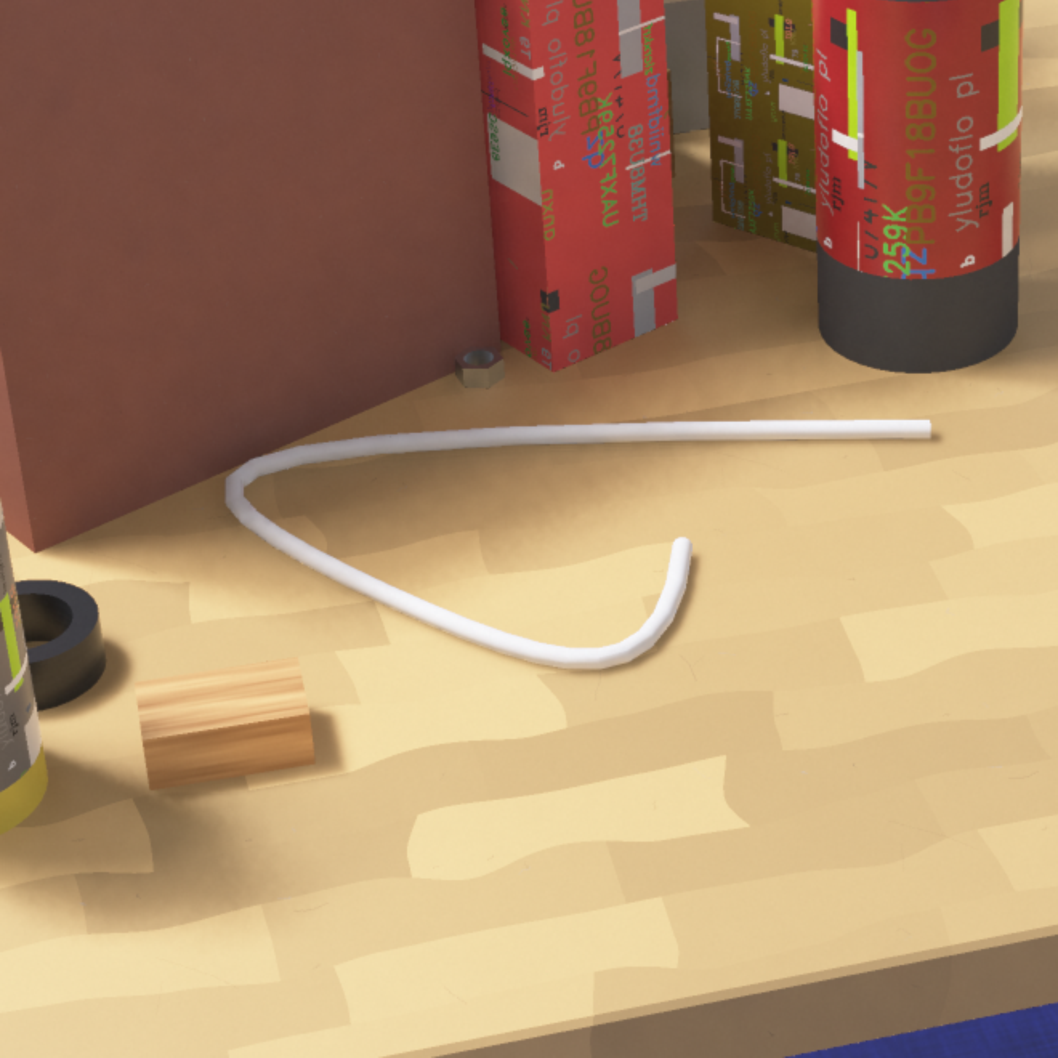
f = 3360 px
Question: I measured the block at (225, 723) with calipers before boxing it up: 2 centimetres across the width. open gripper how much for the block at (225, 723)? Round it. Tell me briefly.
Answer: 2 centimetres wide.

